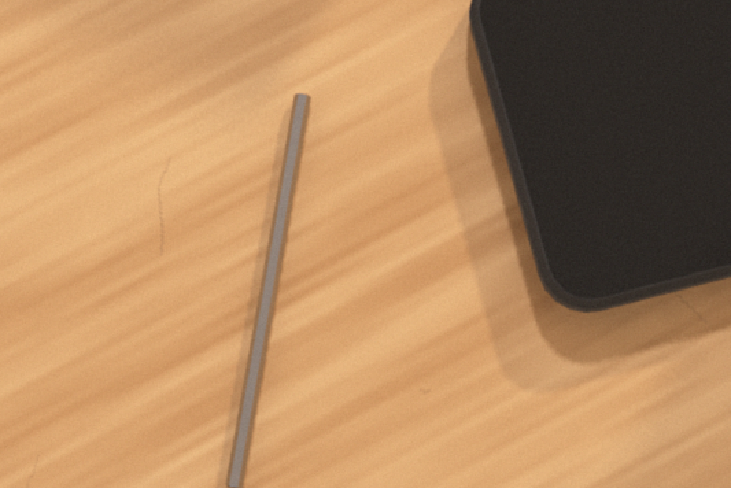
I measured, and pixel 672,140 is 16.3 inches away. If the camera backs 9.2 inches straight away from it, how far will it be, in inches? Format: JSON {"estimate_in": 25.5}
